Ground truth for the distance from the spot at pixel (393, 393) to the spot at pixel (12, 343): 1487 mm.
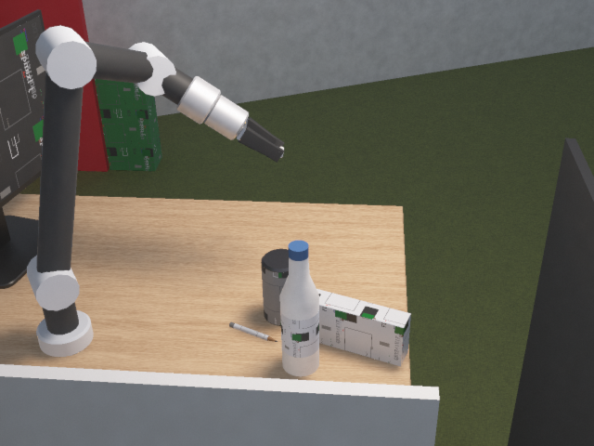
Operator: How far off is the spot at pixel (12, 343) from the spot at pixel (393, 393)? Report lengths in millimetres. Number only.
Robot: 1487
